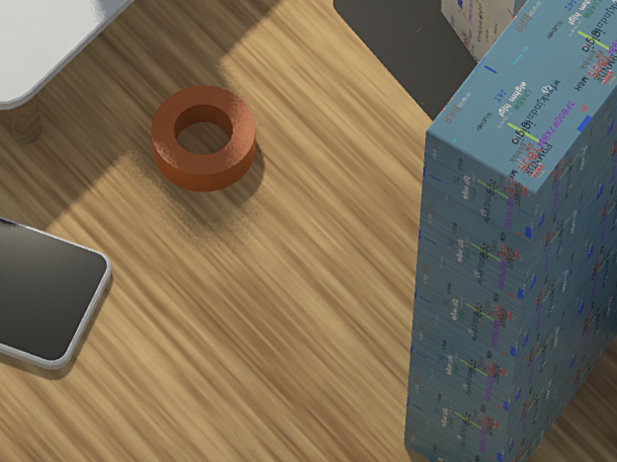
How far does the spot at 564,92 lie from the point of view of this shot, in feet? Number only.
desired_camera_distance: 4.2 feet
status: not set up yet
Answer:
5
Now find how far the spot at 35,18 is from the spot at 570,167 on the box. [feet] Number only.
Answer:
1.4
